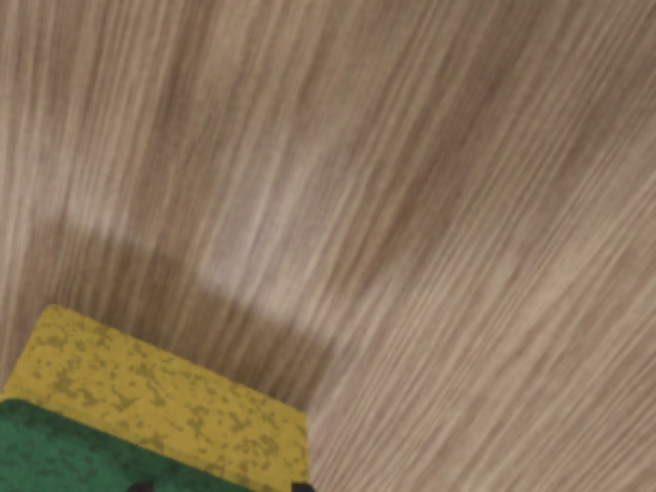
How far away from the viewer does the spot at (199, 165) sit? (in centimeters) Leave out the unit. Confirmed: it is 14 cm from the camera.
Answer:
14
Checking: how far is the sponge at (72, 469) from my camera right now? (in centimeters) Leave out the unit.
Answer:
13.2
